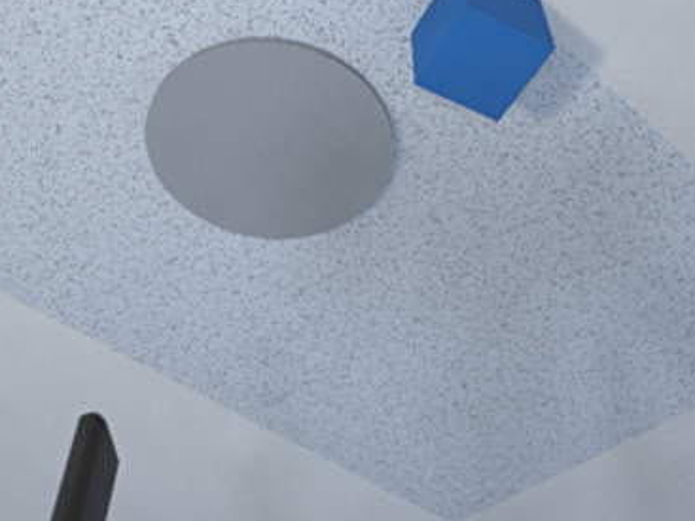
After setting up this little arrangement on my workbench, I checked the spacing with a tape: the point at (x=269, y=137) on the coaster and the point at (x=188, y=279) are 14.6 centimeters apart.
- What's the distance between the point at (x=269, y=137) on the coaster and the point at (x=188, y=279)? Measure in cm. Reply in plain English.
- In the real scene, the point at (x=269, y=137) on the coaster and the point at (x=188, y=279) are separated by 14.6 cm, point to point.
